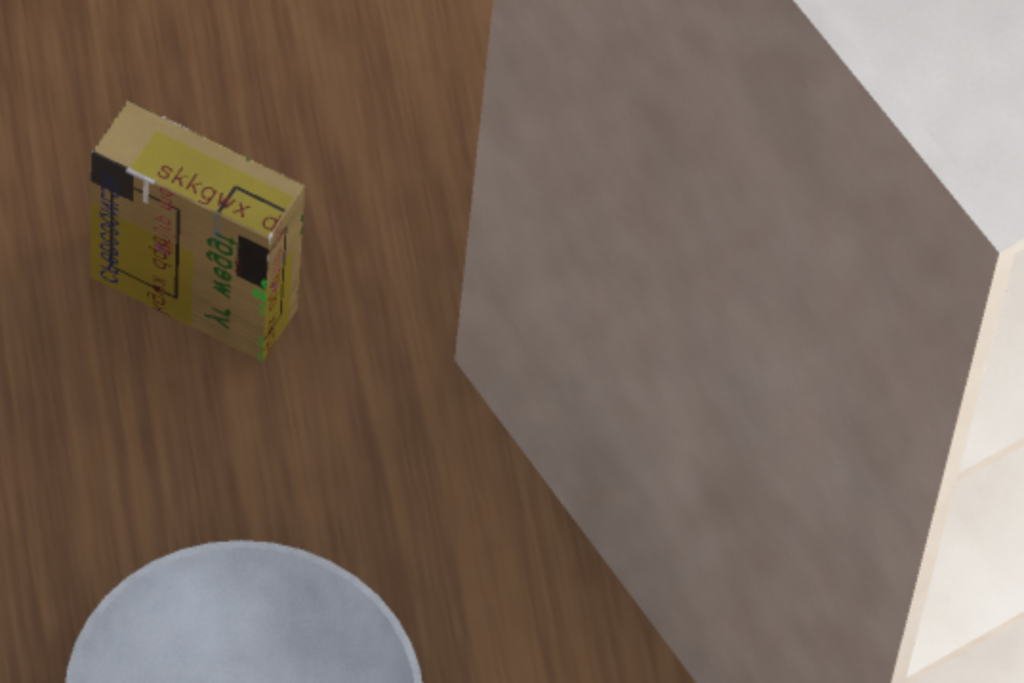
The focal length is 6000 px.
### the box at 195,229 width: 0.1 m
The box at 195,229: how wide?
0.1 m wide.

